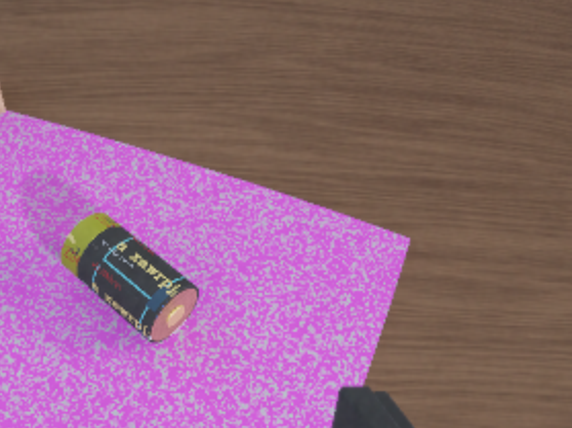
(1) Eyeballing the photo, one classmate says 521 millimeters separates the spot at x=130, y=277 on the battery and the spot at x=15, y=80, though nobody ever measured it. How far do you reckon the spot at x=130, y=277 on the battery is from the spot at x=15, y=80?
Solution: 197 millimeters.
